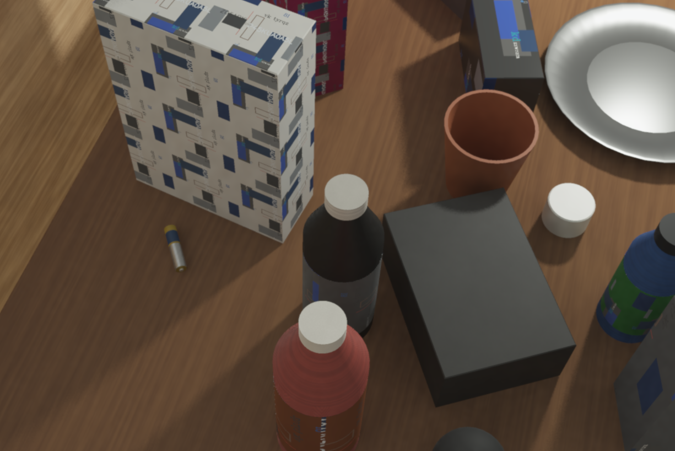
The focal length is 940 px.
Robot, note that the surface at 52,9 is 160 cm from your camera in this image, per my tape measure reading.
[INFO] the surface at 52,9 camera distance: 160 cm
